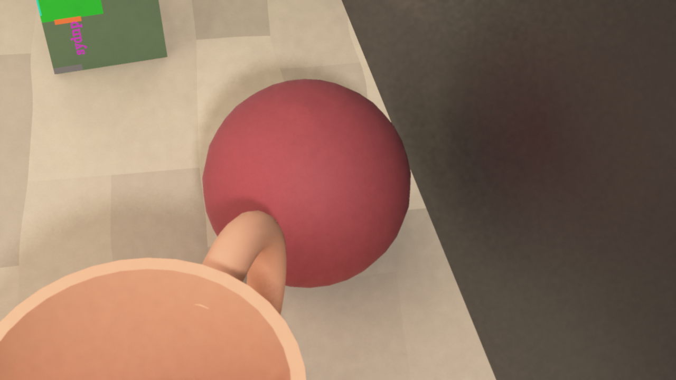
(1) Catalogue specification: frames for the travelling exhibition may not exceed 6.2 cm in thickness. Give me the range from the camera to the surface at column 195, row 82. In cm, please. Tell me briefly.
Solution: The depth is 42.5 cm.
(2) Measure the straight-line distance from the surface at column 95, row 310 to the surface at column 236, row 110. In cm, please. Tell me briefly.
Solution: 8.3 cm
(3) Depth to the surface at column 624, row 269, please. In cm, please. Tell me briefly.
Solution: It's about 23.9 cm away.
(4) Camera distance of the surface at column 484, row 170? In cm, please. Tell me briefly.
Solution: It's roughly 31.7 cm from the lens.
